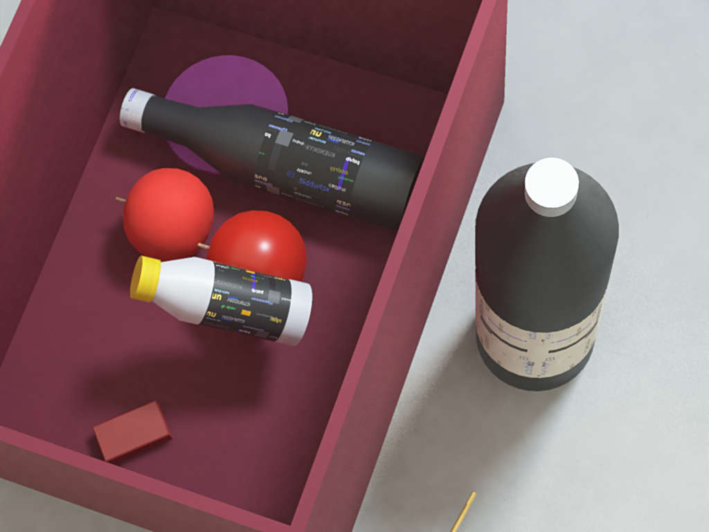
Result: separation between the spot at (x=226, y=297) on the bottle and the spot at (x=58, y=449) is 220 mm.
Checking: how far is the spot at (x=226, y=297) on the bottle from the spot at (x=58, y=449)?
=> I get 220 mm.
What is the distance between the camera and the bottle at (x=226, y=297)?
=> The camera is 1394 mm from the bottle at (x=226, y=297).
